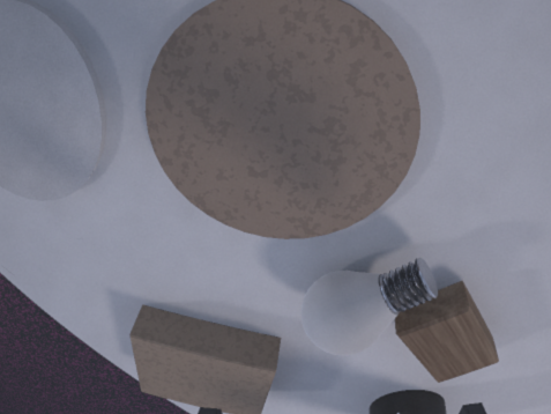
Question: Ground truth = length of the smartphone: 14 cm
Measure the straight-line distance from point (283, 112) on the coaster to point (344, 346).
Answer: 8.6 cm.

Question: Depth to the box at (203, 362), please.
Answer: 19 cm.

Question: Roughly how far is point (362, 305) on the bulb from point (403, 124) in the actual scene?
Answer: 6.5 cm.

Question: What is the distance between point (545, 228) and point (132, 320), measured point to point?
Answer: 21 cm.

